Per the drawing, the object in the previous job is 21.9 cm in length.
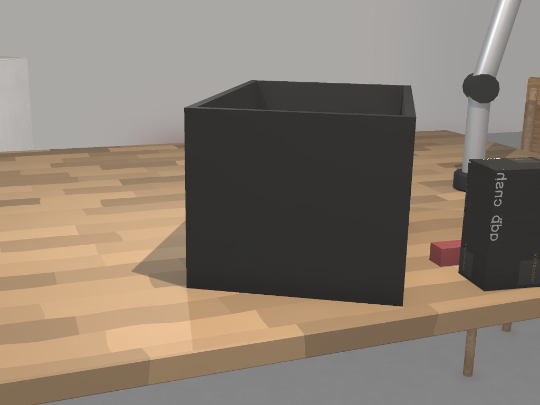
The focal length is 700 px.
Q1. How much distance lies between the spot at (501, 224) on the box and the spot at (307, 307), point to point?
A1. 25.7 cm

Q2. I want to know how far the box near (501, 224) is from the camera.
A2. 84.3 cm

